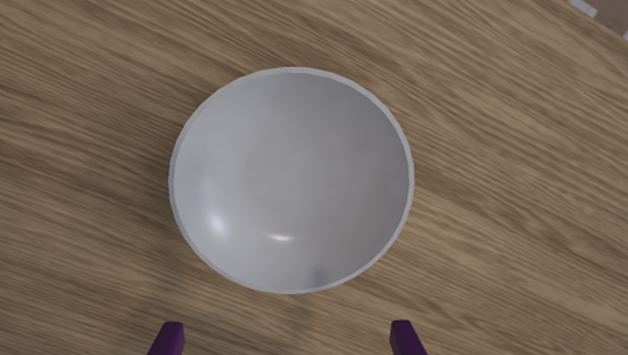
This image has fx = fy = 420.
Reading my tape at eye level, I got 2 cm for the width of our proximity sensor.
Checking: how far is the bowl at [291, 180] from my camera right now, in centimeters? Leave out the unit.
27.2
